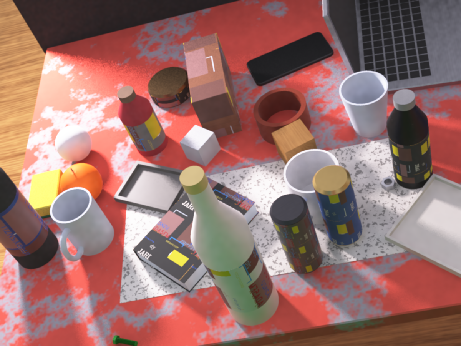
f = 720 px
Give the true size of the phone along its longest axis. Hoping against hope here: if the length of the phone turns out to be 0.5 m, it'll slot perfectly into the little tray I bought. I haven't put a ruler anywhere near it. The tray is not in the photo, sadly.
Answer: about 0.16 m
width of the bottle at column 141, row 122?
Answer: about 0.06 m
